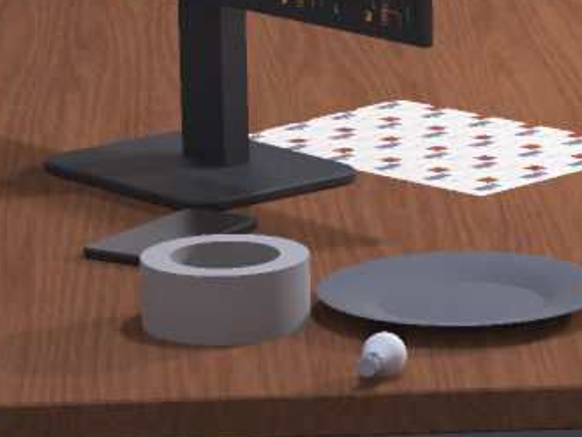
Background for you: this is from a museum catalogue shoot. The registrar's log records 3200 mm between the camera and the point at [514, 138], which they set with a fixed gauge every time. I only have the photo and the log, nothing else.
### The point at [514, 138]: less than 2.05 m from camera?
nope

